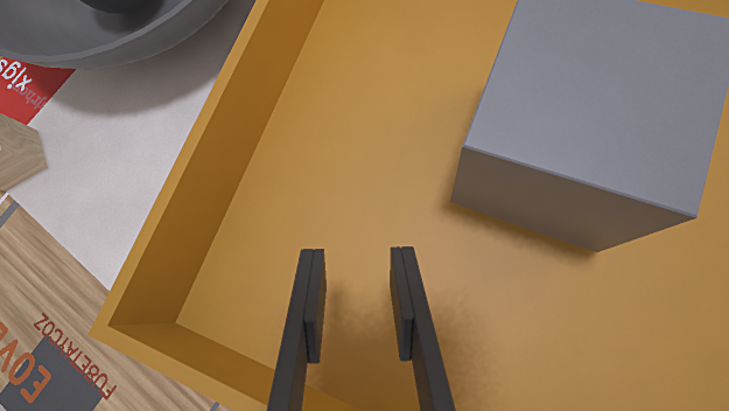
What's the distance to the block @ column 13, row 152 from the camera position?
17.7 cm
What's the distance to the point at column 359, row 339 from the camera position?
14.6 cm
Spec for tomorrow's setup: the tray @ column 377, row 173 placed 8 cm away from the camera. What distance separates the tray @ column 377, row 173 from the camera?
16.2 cm
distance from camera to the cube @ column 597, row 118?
9.8 cm
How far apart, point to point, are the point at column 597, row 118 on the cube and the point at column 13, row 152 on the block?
23.4 cm
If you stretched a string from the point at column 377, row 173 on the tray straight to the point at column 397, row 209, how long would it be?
1.8 cm
